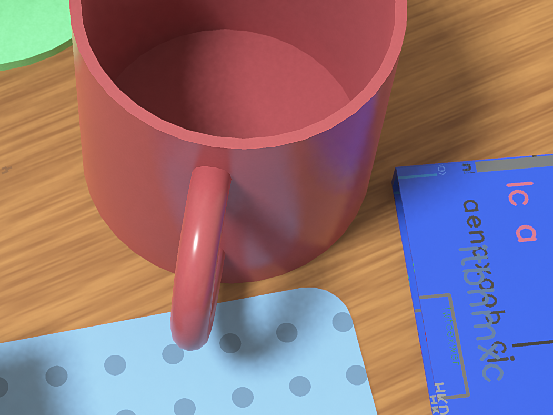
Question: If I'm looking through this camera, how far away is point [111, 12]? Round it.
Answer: 0.47 meters

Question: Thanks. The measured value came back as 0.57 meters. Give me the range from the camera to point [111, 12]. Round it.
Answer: 0.57 meters

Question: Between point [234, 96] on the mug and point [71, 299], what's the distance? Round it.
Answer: 0.1 meters

